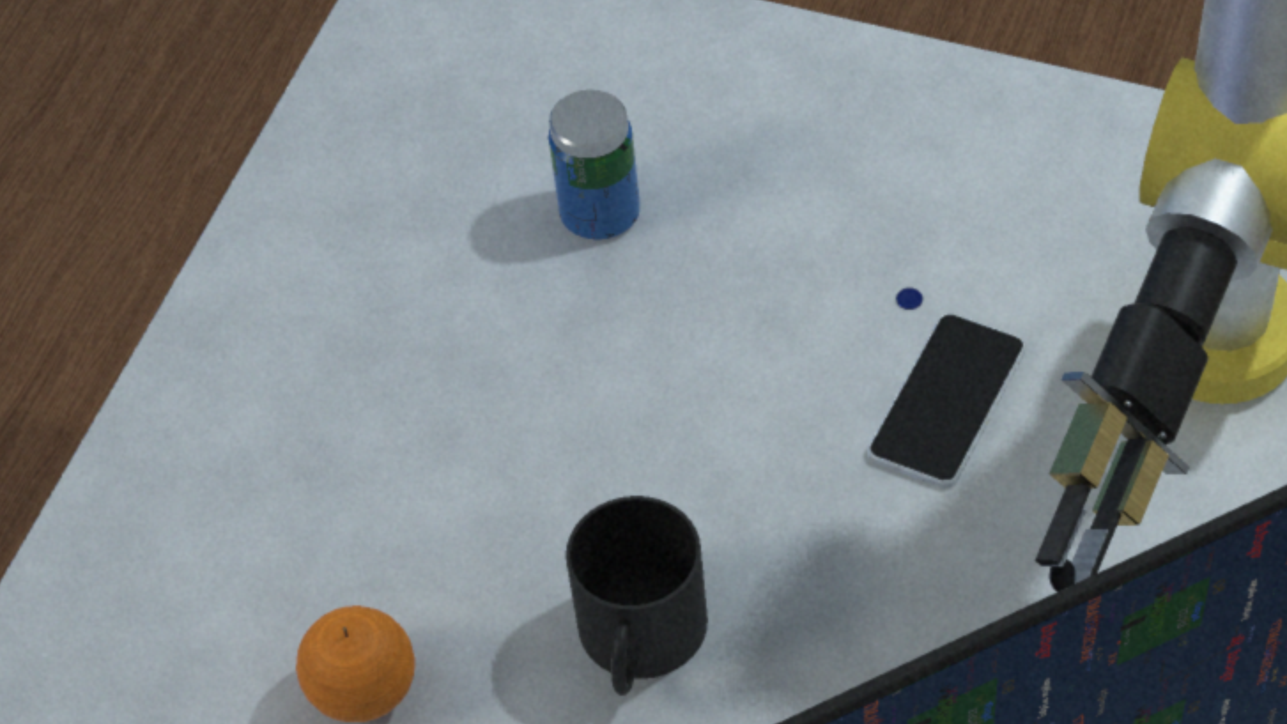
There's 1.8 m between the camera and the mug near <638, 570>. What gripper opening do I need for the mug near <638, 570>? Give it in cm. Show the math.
Distance from the camera ≈ 180.0 cm (your figure)
Edges: (573, 605), (704, 581)
Size in the image = √((704 - 573)² + (605 - 581)²) = 133 px
Focal length ≈ 2660 px
Real size = distance from the camera · size in the image / focal length = 180.0 · 133 / 2660 = 9.0 cm
